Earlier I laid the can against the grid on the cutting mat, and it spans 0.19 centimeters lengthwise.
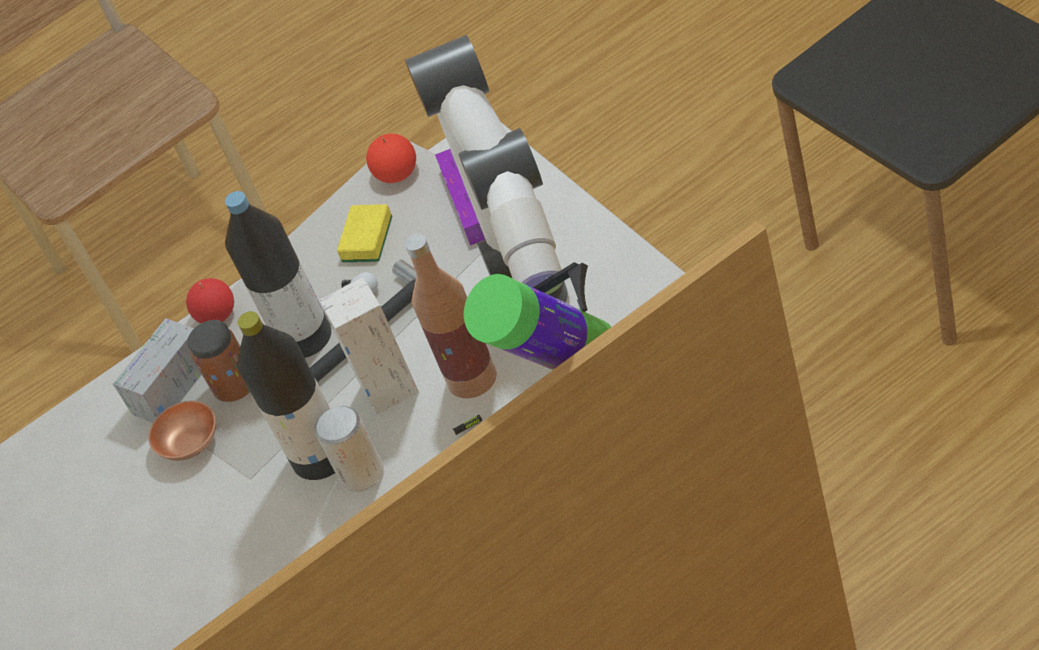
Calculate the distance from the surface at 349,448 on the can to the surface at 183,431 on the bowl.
35 centimeters.
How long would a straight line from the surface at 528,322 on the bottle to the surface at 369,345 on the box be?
40 centimeters.
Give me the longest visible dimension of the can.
It looks closer to 13 centimeters, so I'd double-check that 0.19 centimeters.
